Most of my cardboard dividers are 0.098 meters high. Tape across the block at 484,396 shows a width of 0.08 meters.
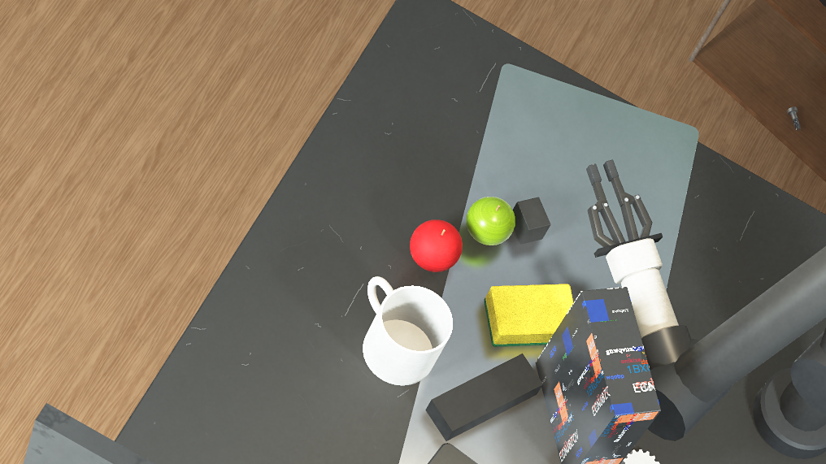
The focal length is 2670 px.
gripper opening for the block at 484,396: 0.08 meters
